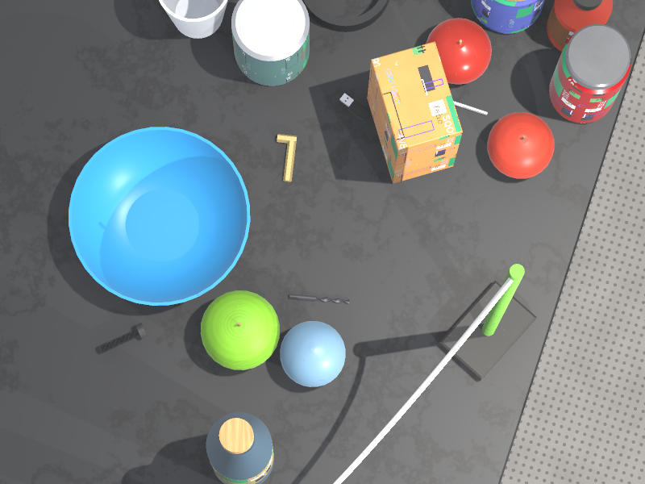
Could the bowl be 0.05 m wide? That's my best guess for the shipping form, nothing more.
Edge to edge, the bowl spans 0.17 m.
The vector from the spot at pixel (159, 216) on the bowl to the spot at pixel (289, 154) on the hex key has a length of 0.14 m.
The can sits 2.47 m from the camera.
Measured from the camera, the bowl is 2.55 m away.
